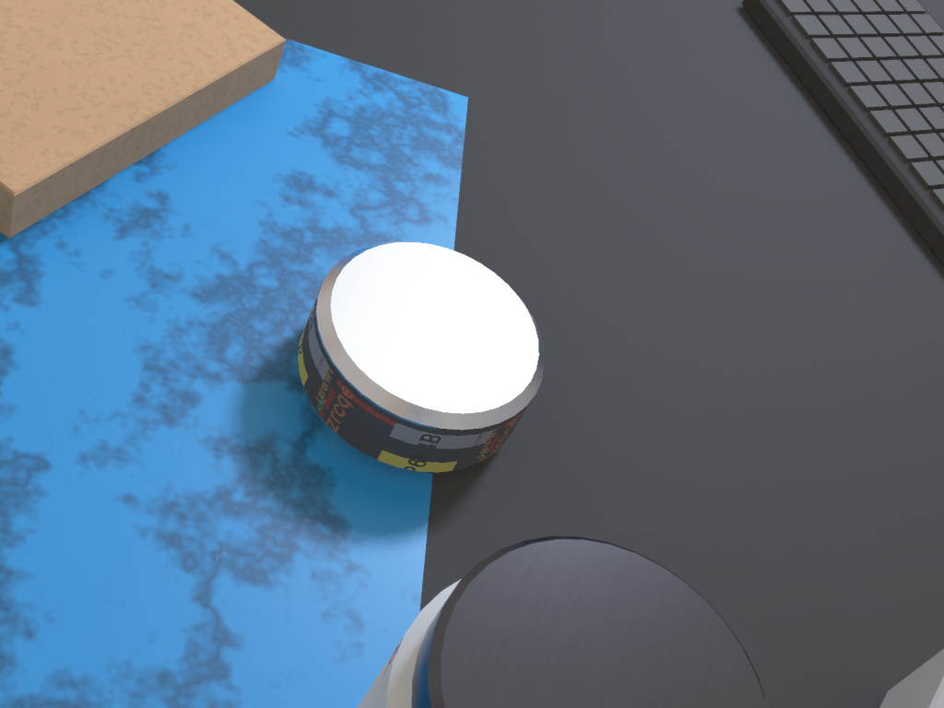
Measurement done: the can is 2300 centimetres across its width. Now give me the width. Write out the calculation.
2300 centimetres can't be right, so I'll go by the picture.
Distance from the camera ~ 45.7 cm
Edges: (313, 304), (525, 410)
Size in pixels = sqrt((525 - 313)**2 + (410 - 304)**2) = 237 px
Focal length ~ 1320 px
Actual size = distance from the camera * size in pixels / focal length = 45.7 * 237 / 1320 = 8.2 cm
